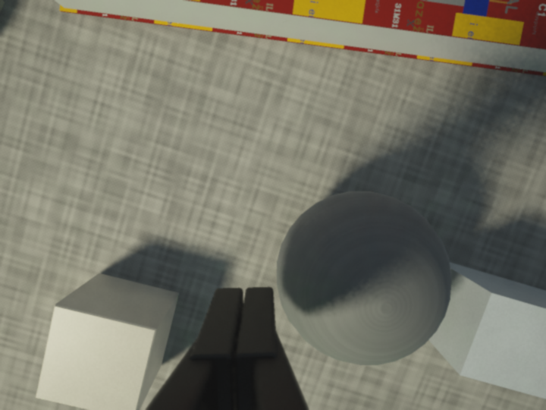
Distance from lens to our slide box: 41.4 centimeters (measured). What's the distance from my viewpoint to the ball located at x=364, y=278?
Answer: 11.8 centimeters
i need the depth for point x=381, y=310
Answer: 11.7 centimeters
